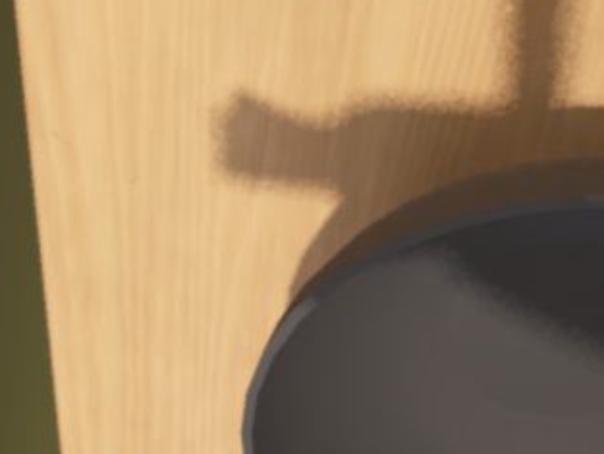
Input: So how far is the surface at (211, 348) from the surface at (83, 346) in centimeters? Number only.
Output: 4.8
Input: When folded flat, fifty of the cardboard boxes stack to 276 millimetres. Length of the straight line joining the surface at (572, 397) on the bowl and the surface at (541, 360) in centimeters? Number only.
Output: 1.8
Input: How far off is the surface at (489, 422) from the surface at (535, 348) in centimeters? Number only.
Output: 3.4
